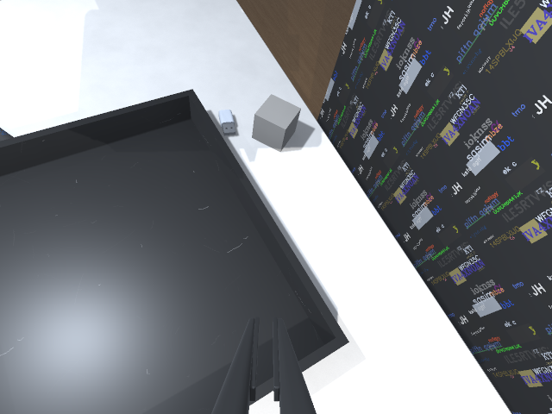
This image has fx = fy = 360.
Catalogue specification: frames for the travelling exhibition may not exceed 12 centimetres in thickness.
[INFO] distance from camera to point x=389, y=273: 32 centimetres
